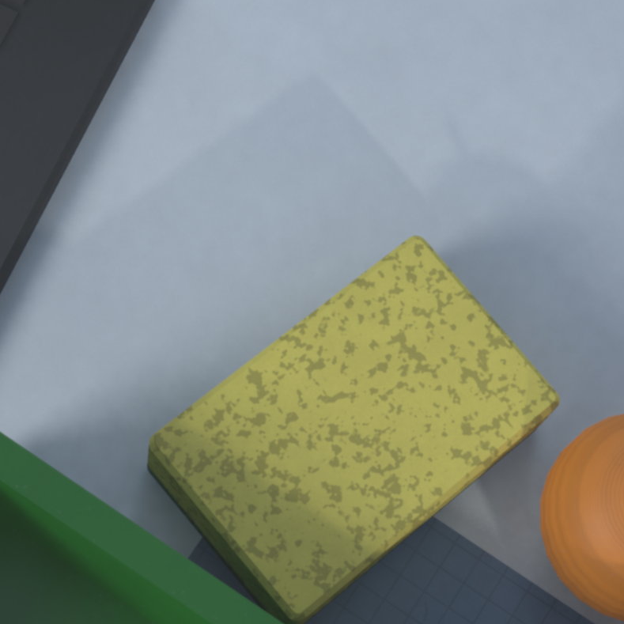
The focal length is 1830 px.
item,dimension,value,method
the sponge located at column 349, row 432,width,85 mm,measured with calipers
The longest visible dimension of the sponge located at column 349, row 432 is 133 mm.
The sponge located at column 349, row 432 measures 85 mm across.
